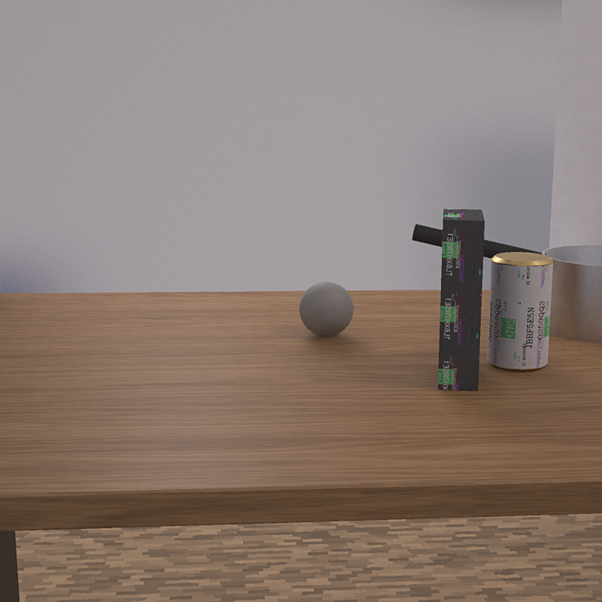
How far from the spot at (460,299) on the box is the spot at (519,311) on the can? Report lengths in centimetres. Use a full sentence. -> The direct distance between the spot at (519,311) on the can and the spot at (460,299) on the box works out to 9.9 cm.
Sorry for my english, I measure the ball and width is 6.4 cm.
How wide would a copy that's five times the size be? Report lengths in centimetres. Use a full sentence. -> That would be 32 cm.
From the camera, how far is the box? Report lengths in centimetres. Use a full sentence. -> The z-distance from the camera to the box is 98.6 cm.
